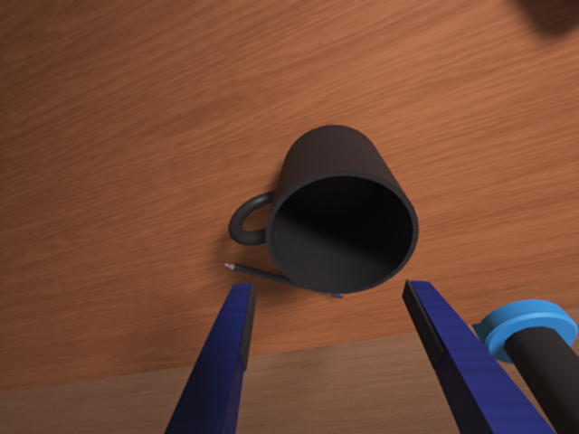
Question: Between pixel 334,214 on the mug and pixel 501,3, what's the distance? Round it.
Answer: 0.18 meters

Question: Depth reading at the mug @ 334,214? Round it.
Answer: 0.26 meters

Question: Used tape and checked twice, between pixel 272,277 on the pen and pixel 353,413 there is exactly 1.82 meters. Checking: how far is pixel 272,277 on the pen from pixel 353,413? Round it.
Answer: 1.82 meters

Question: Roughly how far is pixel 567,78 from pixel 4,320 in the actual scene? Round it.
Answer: 0.68 meters

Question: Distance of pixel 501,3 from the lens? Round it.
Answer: 0.17 meters

